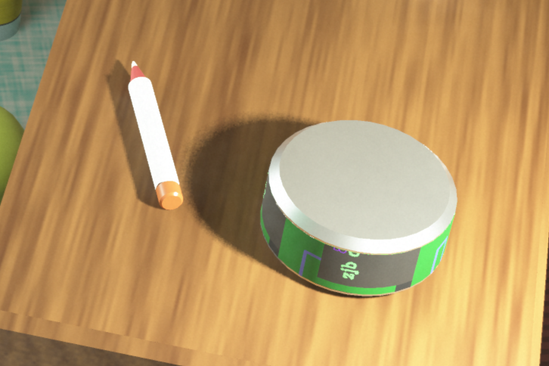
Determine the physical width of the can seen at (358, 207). Around 8.3 cm
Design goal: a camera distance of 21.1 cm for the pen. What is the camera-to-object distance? Around 110 cm
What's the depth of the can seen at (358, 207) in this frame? Around 104.9 cm
